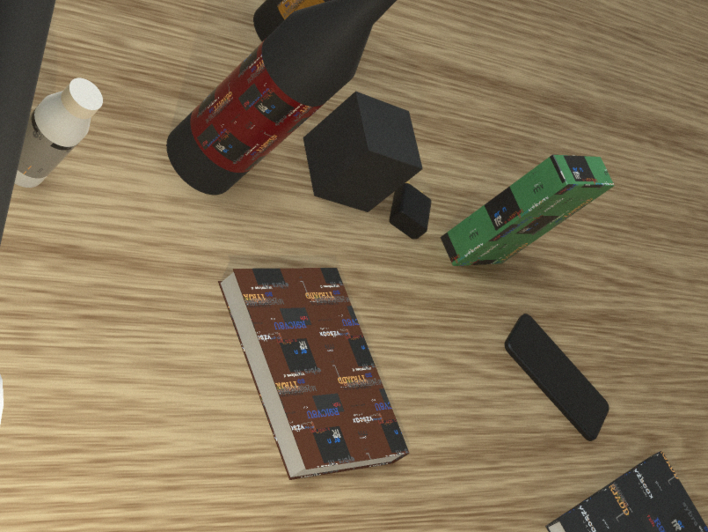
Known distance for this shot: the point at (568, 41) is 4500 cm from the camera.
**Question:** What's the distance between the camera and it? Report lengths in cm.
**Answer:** I think there's been a mix-up: it looks like 193.1 cm, not 4500 cm.

